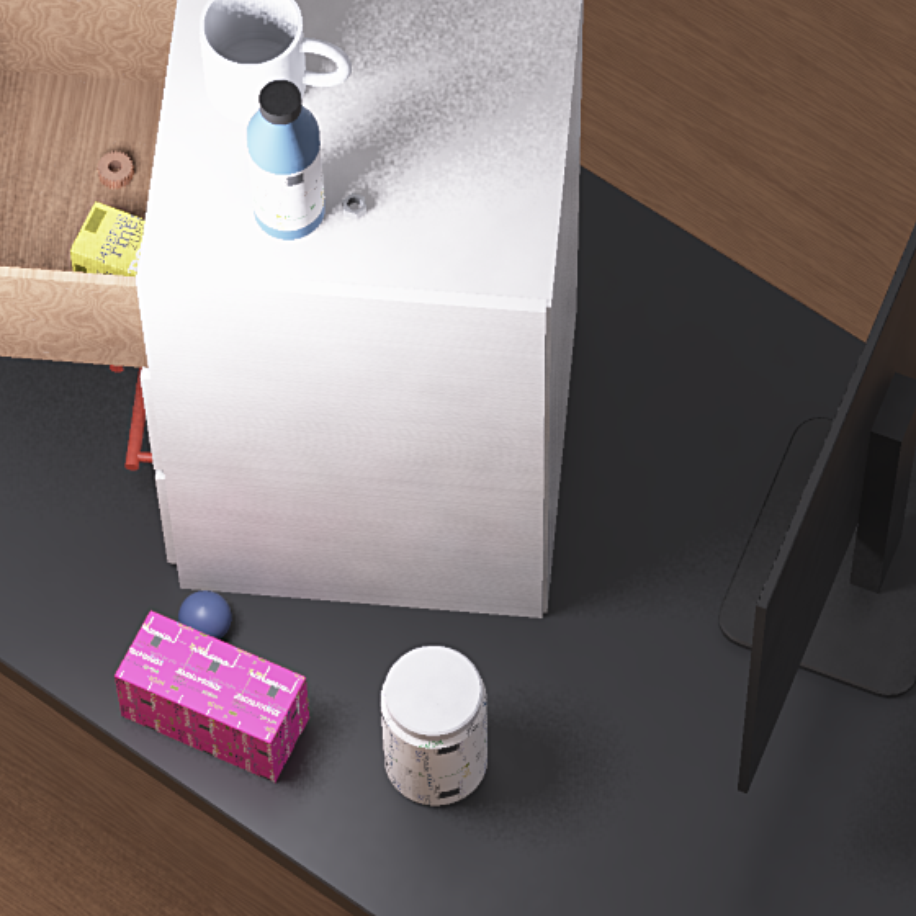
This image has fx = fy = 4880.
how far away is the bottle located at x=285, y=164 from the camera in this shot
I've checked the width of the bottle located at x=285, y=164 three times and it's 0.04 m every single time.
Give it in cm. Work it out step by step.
Real size ≈ 4.0 cm (from the question)
Edges: (250, 162), (320, 156)
Apparent size = √((320 - 250)² + (162 - 156)²) = 70 px
Depth = focal length × real size / apparent size = 4880 × 4.0 / 70 = 278.9 cm
